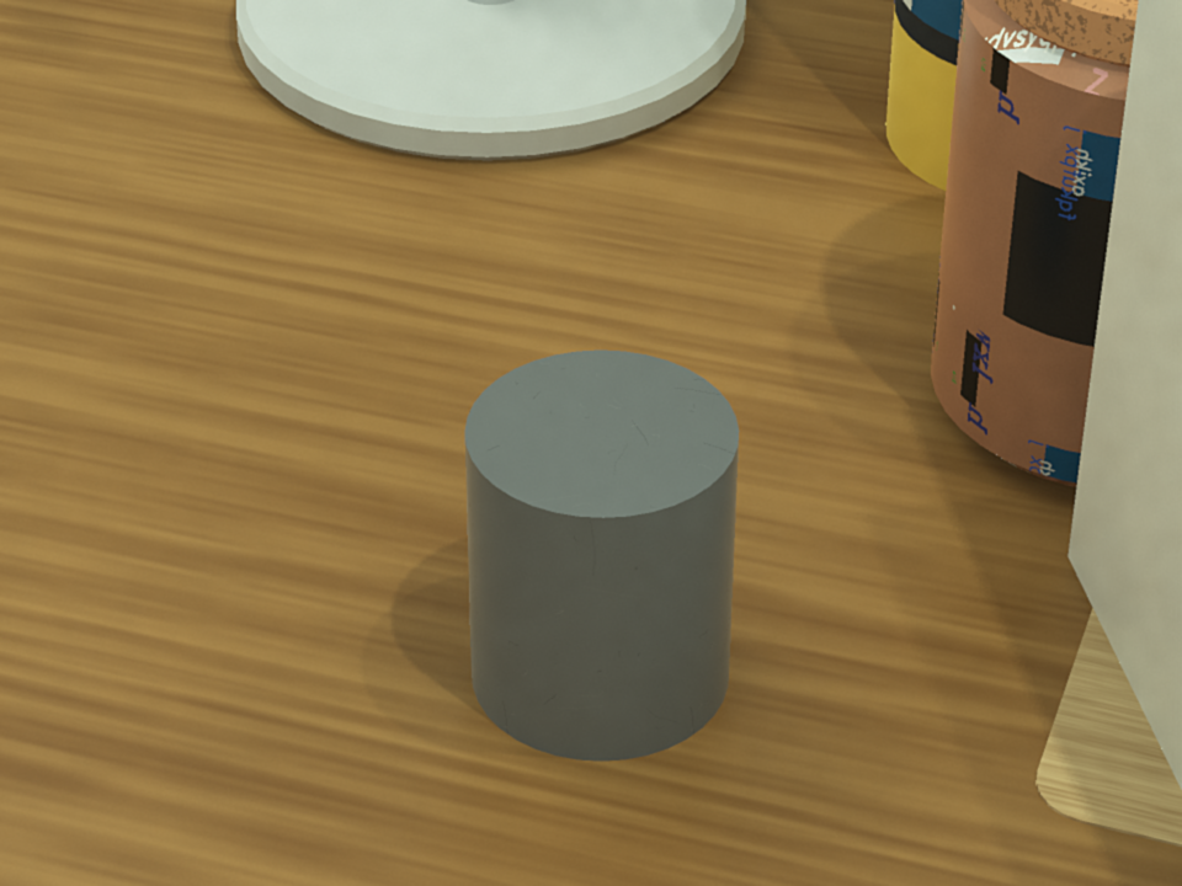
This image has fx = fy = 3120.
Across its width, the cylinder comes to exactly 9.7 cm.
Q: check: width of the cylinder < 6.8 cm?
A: no
